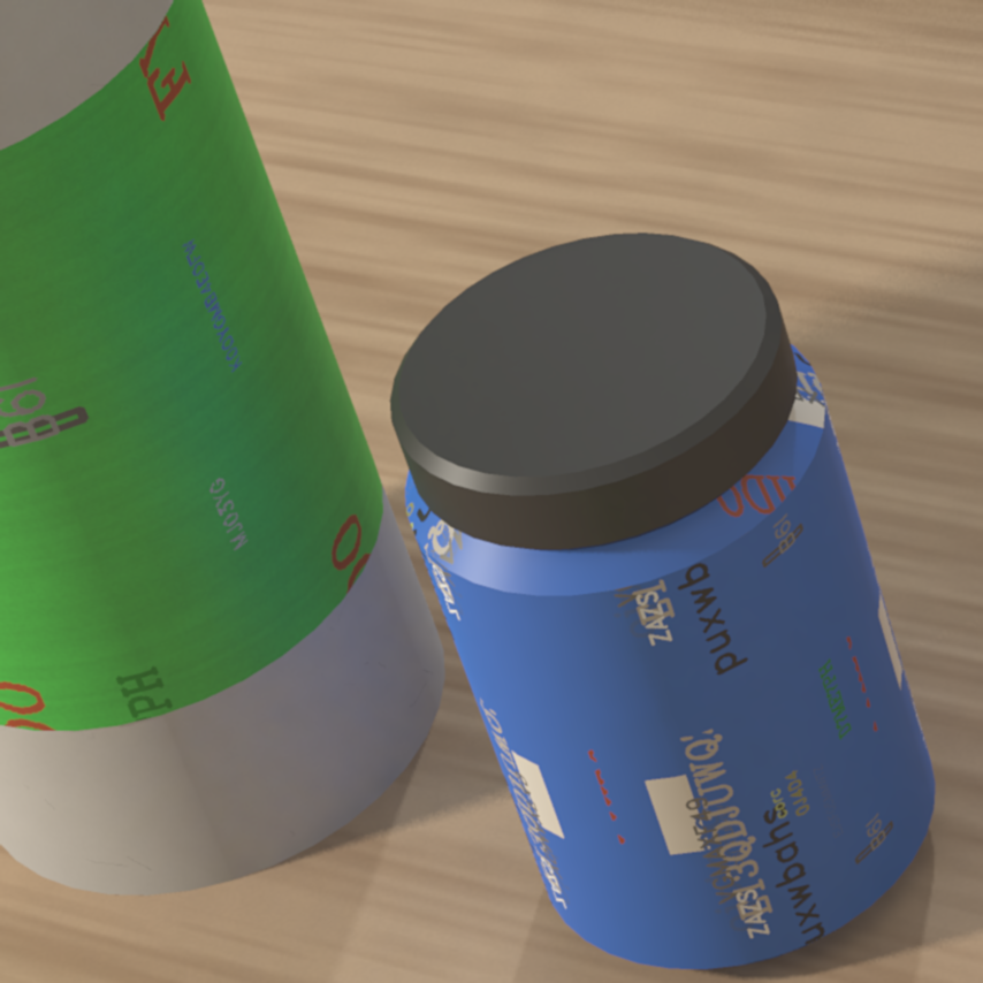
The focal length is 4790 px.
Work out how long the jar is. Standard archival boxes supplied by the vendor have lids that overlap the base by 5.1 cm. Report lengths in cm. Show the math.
Distance from the camera ≈ 76.9 cm
Edges: (540, 251), (798, 947)
Apparent size = √((798 - 540)² + (947 - 251)²) = 742 px
True size = distance from the camera · apparent size / focal length = 76.9 · 742 / 4790 = 11.9 cm
